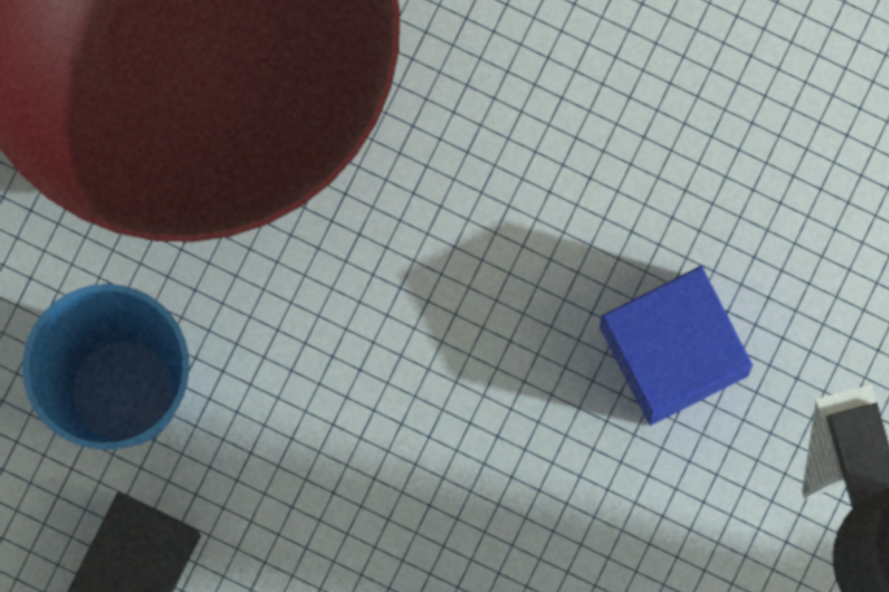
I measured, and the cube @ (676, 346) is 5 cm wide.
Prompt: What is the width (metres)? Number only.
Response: 0.05

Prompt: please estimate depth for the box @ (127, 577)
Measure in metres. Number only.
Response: 2.29

